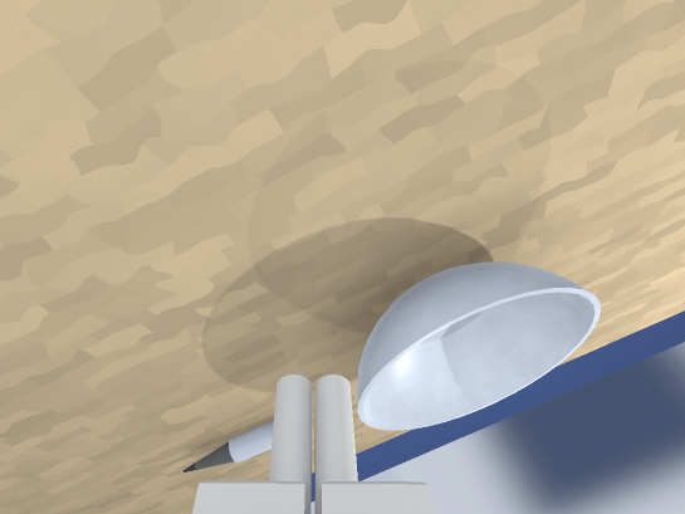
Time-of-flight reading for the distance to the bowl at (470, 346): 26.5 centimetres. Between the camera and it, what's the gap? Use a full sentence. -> The distance between the lens and the bowl at (470, 346) is 26.5 centimetres.
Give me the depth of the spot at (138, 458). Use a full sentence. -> In camera coordinates, the spot at (138, 458) has a depth of 26.3 centimetres.
